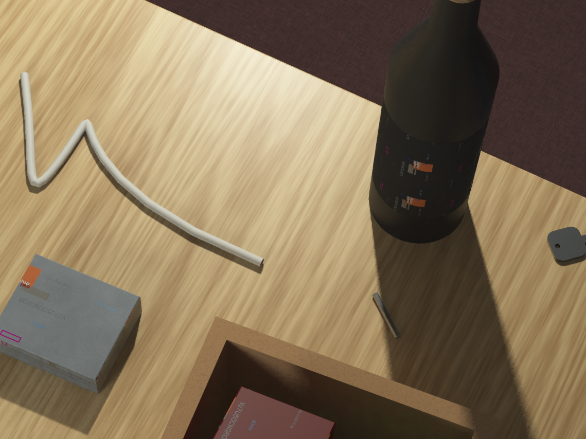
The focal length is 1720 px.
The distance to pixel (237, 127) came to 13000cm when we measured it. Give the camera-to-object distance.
13000cm can't be right. It looks like about 136.1cm.

